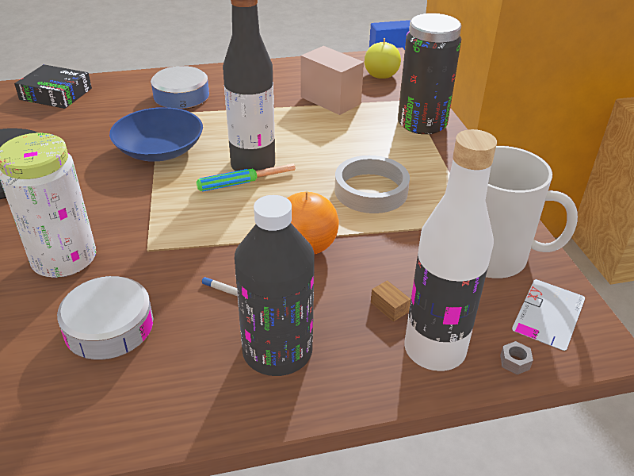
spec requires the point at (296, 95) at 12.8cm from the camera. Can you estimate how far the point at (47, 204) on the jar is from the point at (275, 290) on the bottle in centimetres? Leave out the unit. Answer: 26.1
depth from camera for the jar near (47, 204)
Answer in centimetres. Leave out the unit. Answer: 63.3
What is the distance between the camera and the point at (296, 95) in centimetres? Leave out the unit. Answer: 102.6
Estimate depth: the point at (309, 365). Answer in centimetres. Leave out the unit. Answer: 61.2
